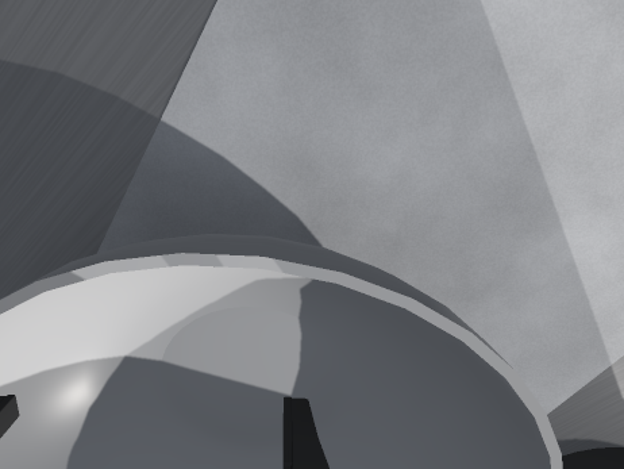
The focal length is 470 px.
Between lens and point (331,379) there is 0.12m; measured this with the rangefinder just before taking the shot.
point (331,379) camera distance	0.12m
